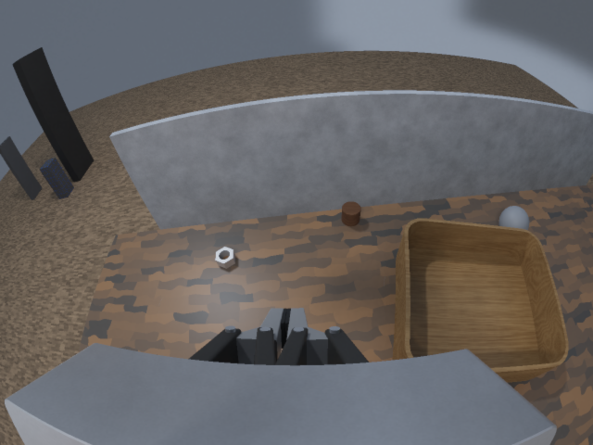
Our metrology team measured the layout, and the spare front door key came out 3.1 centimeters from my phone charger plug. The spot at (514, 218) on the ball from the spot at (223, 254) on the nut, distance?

~55.2 centimeters

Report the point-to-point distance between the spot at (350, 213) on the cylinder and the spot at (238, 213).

~39.9 centimeters

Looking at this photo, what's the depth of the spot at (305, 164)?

~70 centimeters

